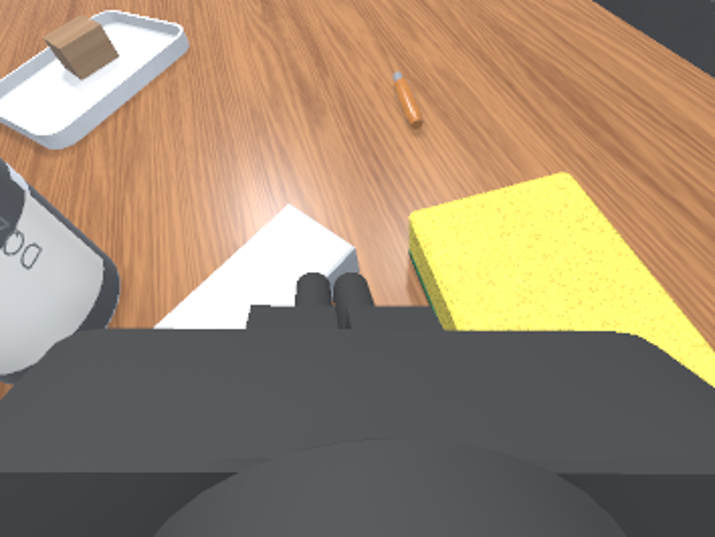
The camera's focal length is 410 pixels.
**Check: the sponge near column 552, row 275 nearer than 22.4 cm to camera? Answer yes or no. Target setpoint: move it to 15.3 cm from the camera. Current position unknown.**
Yes

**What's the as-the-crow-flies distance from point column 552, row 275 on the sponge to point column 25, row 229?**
19 cm

